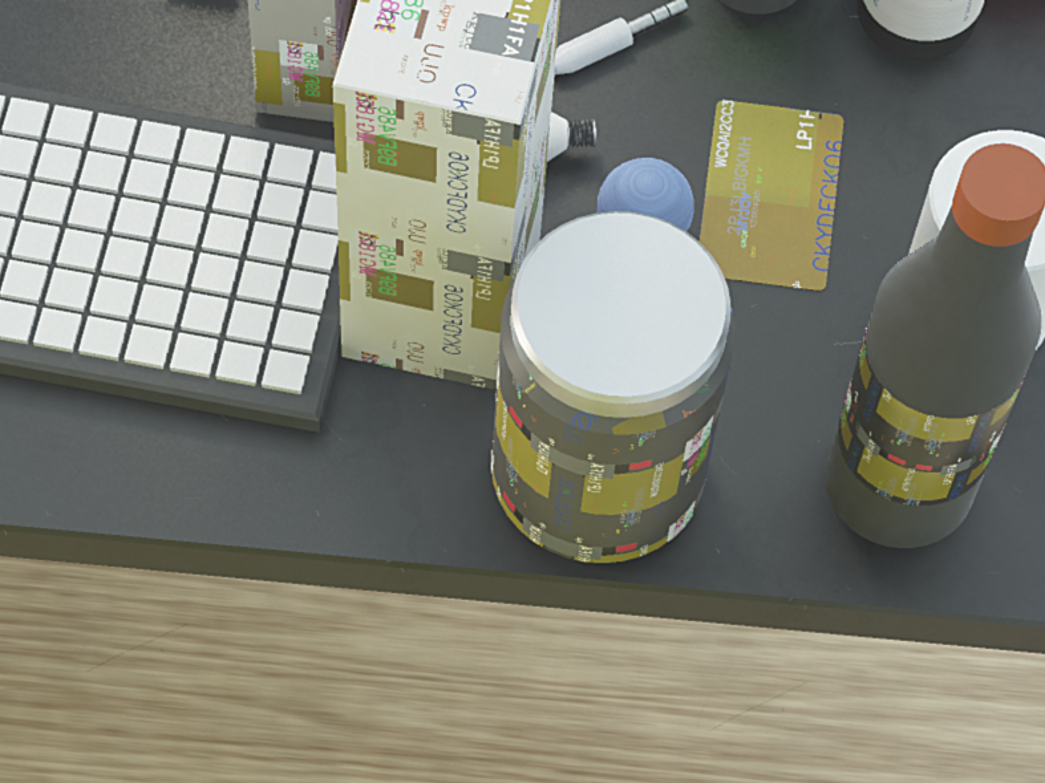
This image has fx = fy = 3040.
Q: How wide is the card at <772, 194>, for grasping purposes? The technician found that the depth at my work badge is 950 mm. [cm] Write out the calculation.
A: Distance from the camera ≈ 127.4 cm
Opposite edges: (707, 187), (833, 203)
Size in the image = sqrt((833 - 707)^2 + (203 - 187)^2) = 127 px
Real size = distance from the camera * size in the image / focal length = 127.4 * 127 / 3040 = 5.3 cm
